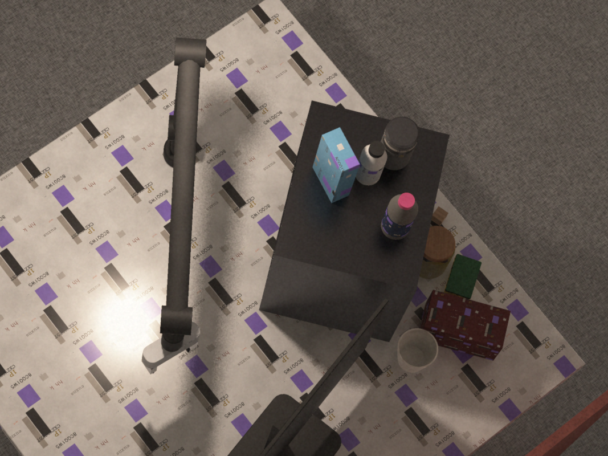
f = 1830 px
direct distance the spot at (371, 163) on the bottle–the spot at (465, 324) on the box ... 48 centimeters
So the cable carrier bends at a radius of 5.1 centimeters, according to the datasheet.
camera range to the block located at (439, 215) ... 393 centimeters
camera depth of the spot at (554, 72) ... 478 centimeters
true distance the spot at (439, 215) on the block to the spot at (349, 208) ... 43 centimeters
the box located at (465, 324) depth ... 378 centimeters
